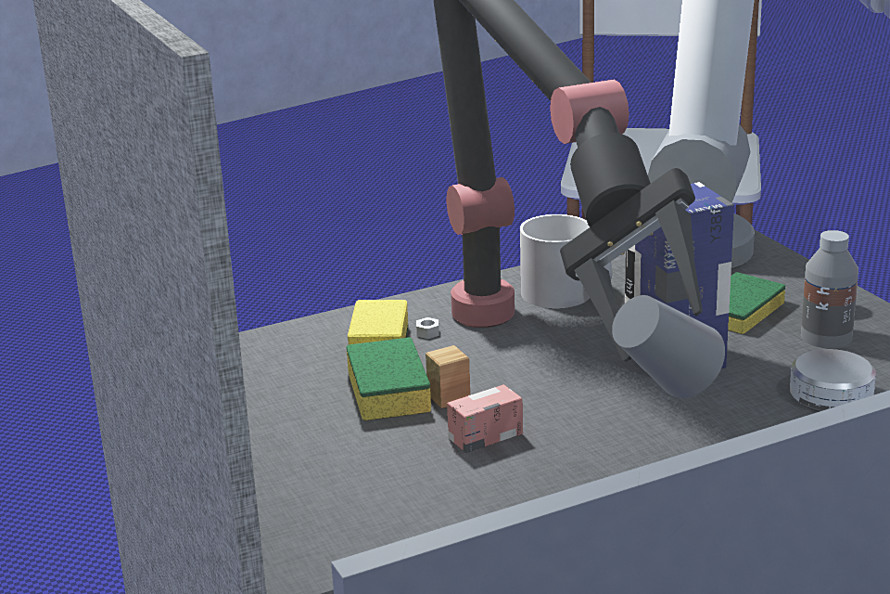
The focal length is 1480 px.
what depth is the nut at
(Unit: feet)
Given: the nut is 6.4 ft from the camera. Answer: Based on your figure, 6.4 ft.
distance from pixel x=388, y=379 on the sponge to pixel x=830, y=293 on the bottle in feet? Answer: It comes to 1.9 ft.
